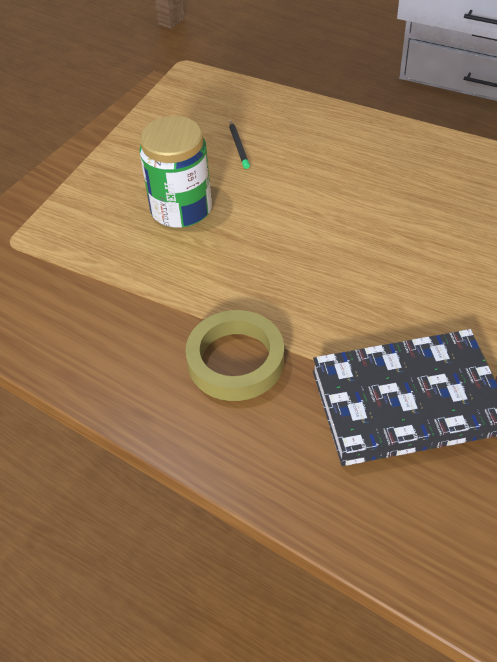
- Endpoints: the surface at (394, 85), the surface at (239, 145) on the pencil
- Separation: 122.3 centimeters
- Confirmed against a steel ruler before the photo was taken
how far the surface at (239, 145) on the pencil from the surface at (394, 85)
122.3 centimeters

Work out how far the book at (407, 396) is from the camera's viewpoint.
61 centimeters

